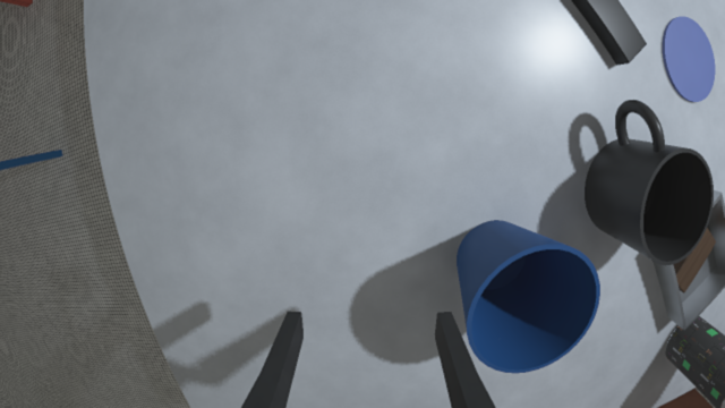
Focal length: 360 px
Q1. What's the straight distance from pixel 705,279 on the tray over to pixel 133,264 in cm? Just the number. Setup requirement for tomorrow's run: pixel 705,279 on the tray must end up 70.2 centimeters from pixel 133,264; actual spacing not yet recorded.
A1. 61.9

